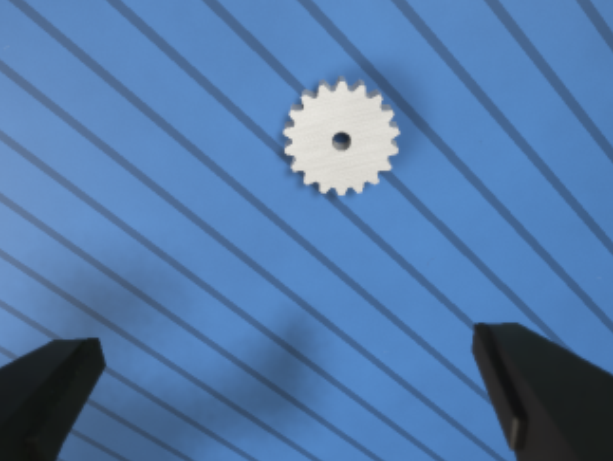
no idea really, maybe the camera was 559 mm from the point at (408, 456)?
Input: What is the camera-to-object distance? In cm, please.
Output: about 30.5 centimeters
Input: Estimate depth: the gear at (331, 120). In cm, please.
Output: about 21.6 centimeters
